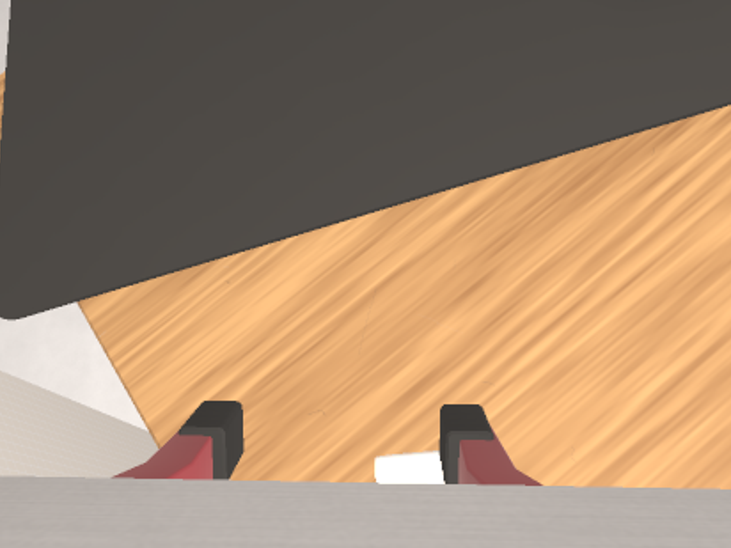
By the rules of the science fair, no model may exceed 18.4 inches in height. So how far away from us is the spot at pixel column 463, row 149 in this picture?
12.1 inches
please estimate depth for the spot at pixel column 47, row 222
13.6 inches
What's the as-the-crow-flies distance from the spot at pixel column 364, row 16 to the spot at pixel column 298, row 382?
8.1 inches
